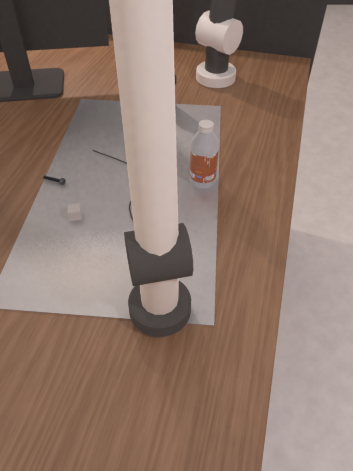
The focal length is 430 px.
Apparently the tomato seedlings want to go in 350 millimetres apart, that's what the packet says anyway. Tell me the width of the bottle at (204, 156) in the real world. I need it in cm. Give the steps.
Distance from the camera ≈ 90.1 cm
Edges: (190, 153), (218, 154)
Apparent span = √((218 − 190)² + (154 − 153)²) = 28 px
Physical span = distance from the camera × apparent span / focal length = 90.1 × 28 / 430 = 5.9 cm
